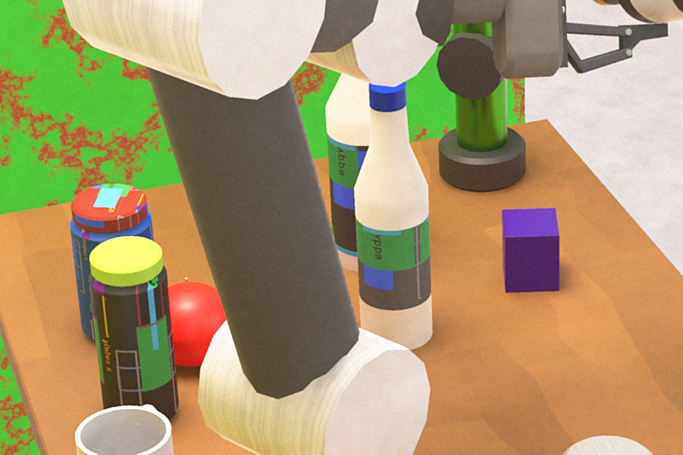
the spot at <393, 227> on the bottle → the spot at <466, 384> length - 0.14 metres
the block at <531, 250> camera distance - 2 metres
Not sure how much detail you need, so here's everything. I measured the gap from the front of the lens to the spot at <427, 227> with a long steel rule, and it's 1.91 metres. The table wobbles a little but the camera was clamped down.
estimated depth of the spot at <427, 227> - 1.91 metres
